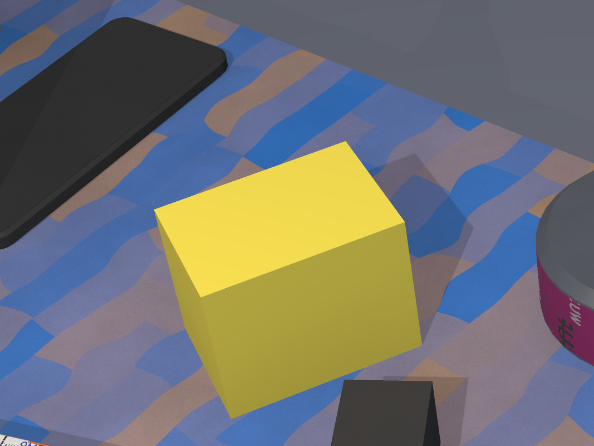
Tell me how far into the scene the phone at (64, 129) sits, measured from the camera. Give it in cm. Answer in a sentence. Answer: The range from the camera to the phone at (64, 129) is 70.2 cm.
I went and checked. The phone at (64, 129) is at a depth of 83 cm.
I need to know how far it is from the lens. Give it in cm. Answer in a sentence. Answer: The range from the camera to the phone at (64, 129) is 83 cm.
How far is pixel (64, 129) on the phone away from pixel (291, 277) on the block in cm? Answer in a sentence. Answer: In the real scene, pixel (64, 129) on the phone and pixel (291, 277) on the block are separated by 23 cm, point to point.
